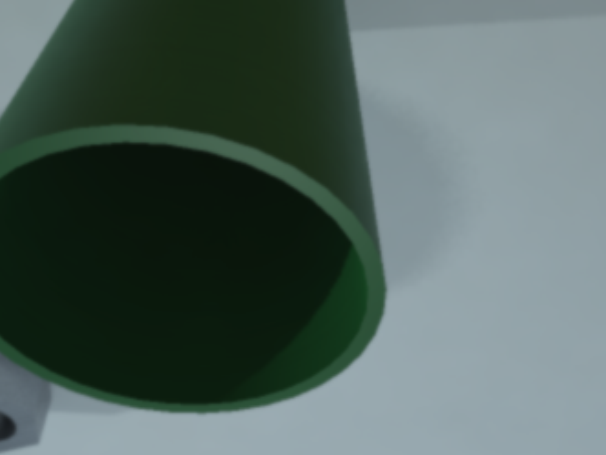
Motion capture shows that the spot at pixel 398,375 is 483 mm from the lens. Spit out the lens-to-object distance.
483 mm
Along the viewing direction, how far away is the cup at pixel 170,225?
~277 mm
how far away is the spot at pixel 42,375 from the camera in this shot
~235 mm
